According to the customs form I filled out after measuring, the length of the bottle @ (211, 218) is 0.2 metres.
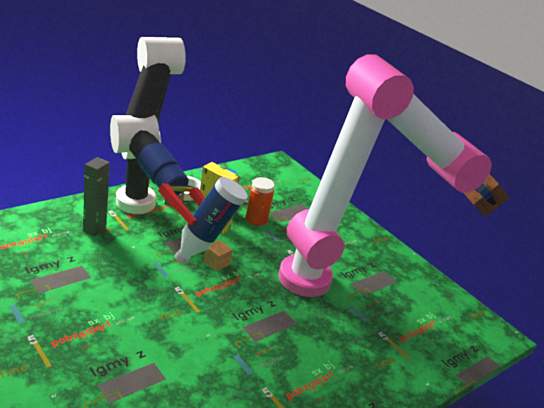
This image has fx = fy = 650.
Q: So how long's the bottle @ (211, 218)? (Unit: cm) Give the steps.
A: True size ≈ 20.0 cm (your figure)
No estimate is needed, so the answer is 20.0 cm.
